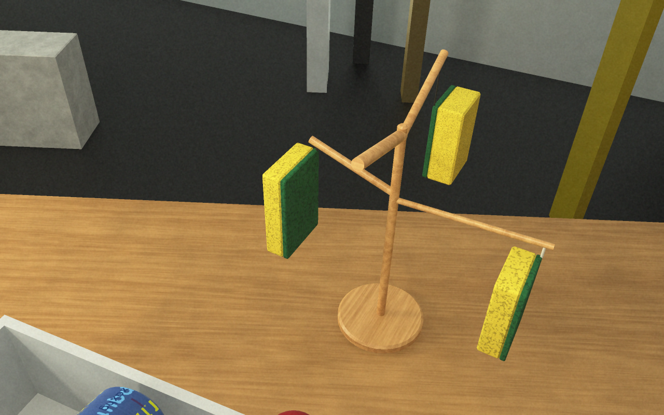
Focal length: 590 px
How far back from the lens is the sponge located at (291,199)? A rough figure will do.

0.63m

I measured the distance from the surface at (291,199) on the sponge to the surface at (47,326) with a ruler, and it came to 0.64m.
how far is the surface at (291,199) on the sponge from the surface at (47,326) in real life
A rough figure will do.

0.64m

